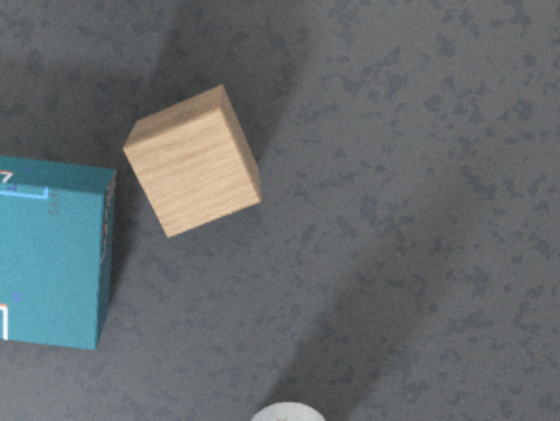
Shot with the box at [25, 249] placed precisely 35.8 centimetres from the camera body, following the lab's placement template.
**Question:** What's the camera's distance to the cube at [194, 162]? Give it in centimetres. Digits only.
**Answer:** 33.3

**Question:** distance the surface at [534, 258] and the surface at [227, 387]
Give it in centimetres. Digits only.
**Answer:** 21.9

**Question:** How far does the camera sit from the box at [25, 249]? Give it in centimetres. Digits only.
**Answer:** 35.8

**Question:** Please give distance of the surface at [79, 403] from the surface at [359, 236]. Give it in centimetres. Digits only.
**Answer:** 23.2

